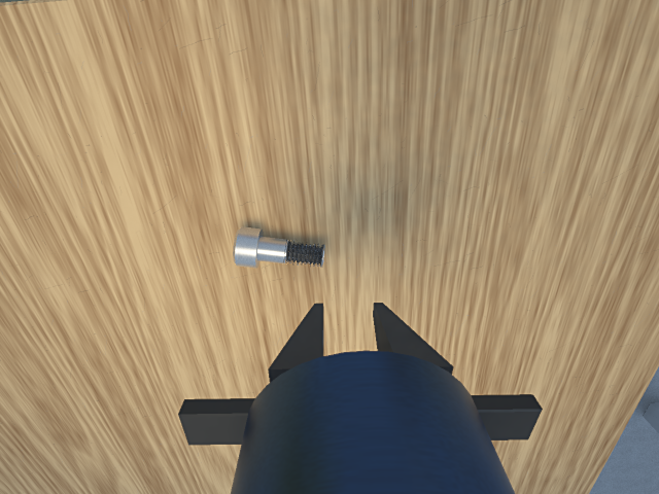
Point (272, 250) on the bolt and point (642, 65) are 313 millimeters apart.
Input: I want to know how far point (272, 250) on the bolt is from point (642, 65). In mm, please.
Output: 313 millimeters.
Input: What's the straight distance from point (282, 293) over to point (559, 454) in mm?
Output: 464 millimeters.
